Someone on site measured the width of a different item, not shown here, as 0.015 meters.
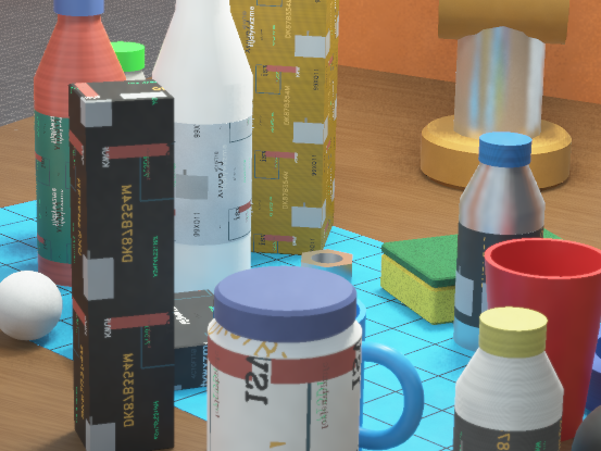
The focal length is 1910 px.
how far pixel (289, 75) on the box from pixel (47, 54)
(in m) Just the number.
0.157
